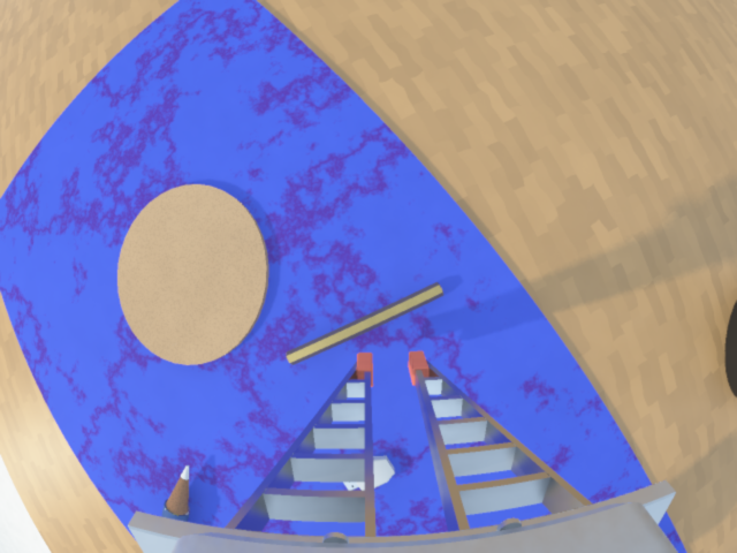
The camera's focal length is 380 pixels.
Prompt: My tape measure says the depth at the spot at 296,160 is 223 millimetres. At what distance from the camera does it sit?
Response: Along the camera's viewing axis, the spot at 296,160 is 223 millimetres out.

